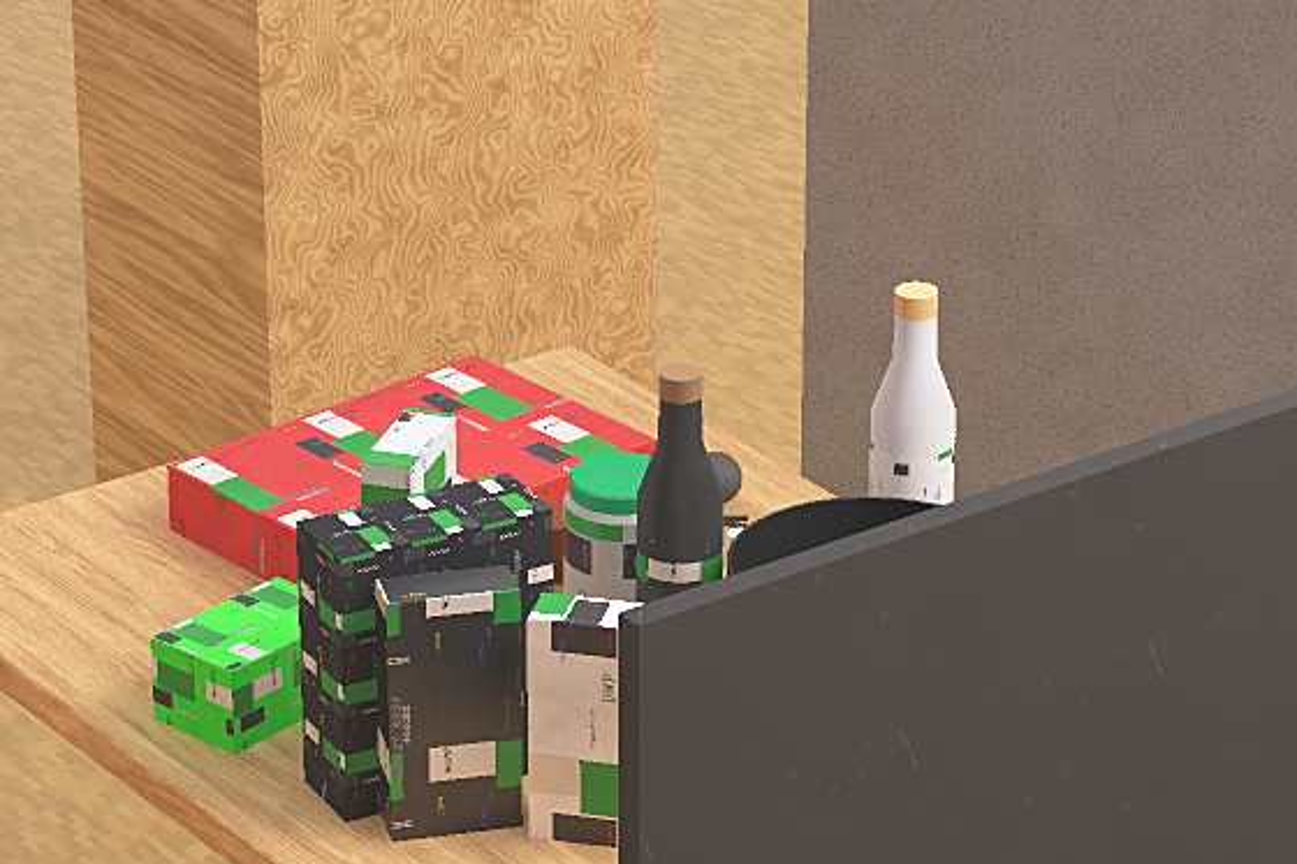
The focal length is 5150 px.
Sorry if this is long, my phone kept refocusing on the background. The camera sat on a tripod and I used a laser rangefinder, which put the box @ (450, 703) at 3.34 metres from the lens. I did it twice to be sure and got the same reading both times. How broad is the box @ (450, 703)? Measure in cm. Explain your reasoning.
Distance from the camera ≈ 334.0 cm (as stated)
Opposite edges: (377, 705), (519, 702)
Size in pixels = √((519 - 377)² + (705 - 702)²) = 142 px
Actual size = distance from the camera × size in pixels / focal length = 334.0 × 142 / 5150 = 9.2 cm
